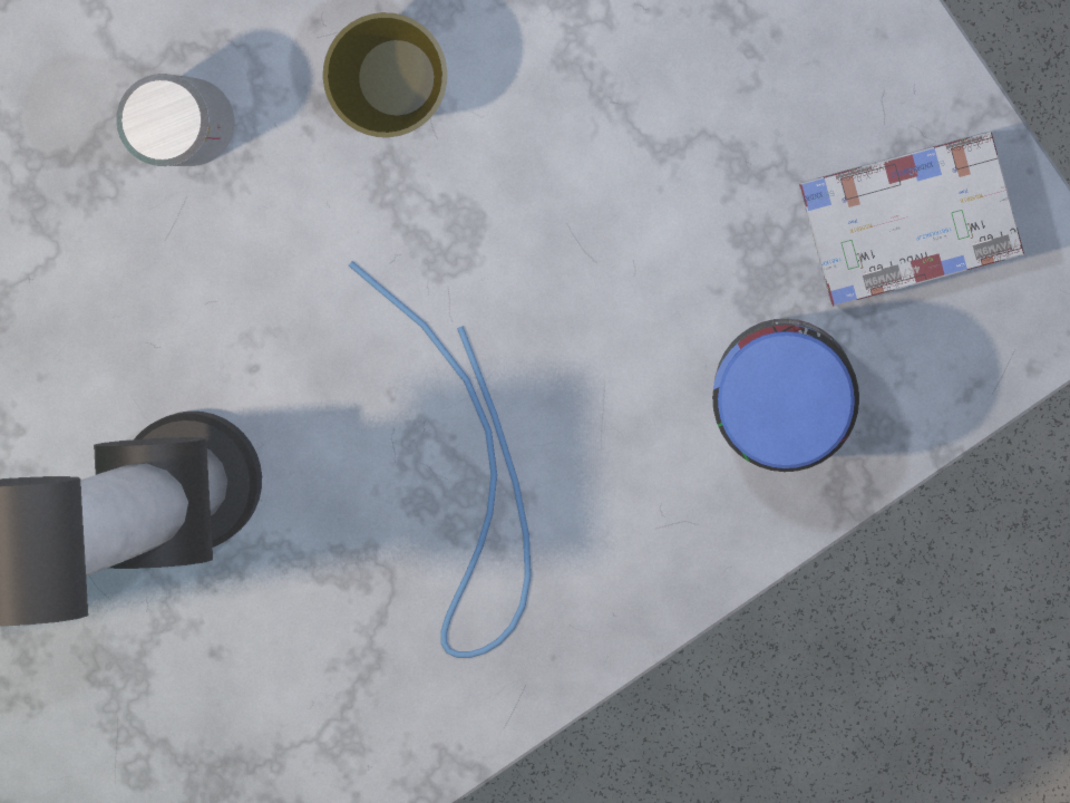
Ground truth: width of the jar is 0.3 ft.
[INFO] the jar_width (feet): 0.3
